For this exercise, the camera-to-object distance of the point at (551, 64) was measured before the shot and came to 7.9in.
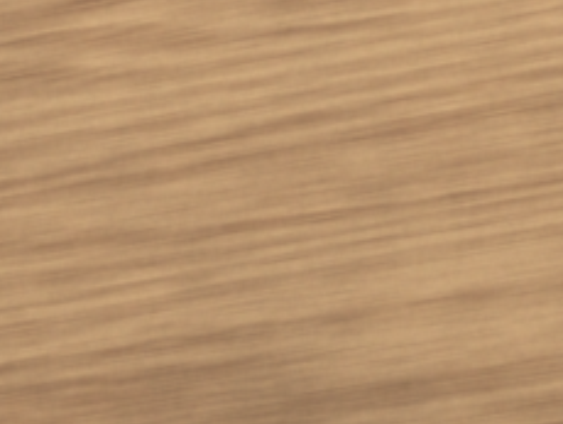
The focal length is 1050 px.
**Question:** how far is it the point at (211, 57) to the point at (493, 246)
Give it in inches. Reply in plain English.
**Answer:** I get 2.6in.

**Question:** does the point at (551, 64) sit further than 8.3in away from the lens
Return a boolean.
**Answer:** False

